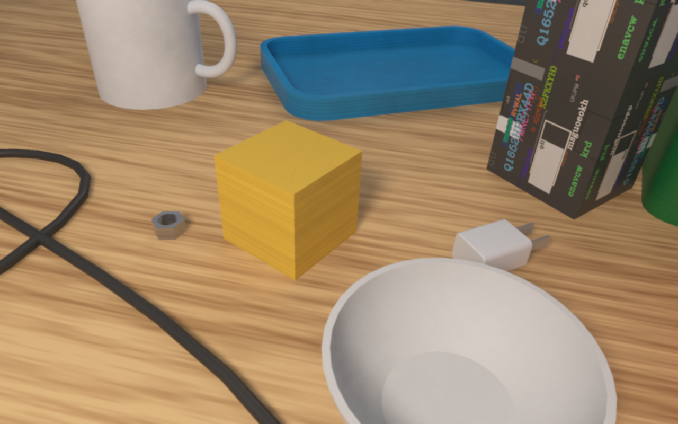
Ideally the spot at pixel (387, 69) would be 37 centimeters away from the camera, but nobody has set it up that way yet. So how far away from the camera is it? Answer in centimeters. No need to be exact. 51 centimeters.
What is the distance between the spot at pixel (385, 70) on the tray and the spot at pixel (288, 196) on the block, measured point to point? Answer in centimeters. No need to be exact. 31 centimeters.
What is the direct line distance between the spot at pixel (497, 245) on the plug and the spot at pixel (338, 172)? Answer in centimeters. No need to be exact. 9 centimeters.
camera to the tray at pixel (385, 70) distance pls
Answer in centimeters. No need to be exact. 51 centimeters.
